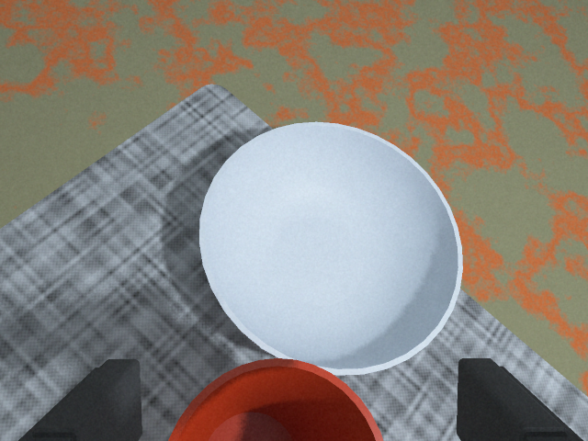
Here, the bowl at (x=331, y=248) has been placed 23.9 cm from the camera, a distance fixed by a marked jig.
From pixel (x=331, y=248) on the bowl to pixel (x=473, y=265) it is 8.1 cm.
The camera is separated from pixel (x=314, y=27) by 30.7 cm.
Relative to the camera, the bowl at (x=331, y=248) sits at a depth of 23.9 cm.
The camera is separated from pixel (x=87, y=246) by 21.9 cm.
